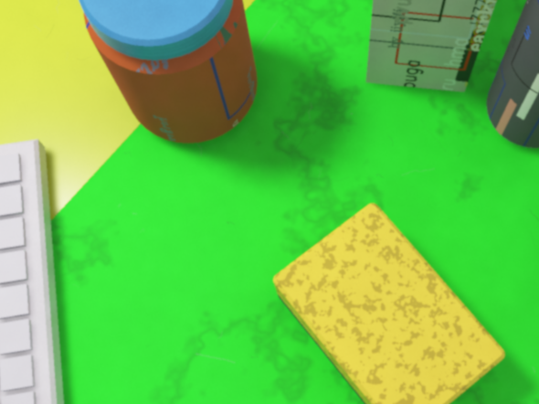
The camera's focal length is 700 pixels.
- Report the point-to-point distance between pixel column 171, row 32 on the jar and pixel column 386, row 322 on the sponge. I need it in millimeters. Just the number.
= 168
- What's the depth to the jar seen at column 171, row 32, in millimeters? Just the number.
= 311
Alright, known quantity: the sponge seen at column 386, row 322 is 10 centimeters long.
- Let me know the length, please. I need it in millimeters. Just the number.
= 100
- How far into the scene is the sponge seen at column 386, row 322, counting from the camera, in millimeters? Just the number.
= 336
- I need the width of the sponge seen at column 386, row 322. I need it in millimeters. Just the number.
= 67
